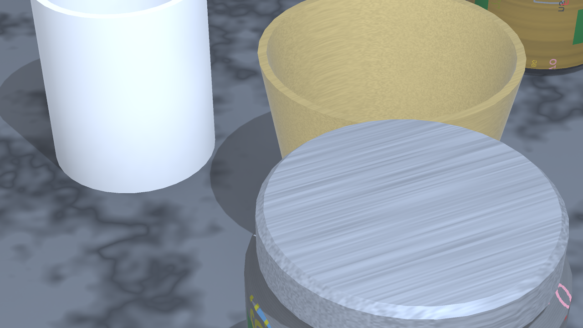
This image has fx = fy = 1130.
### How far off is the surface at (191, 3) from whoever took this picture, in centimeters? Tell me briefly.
Maybe 41.2 cm.

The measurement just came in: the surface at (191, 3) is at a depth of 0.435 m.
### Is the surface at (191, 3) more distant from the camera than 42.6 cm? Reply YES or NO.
YES

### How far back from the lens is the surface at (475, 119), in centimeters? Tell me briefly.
That's 37.3 cm.

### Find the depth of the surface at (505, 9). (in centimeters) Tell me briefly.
52.2 cm.

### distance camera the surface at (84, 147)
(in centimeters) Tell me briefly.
It's 45.8 cm away.

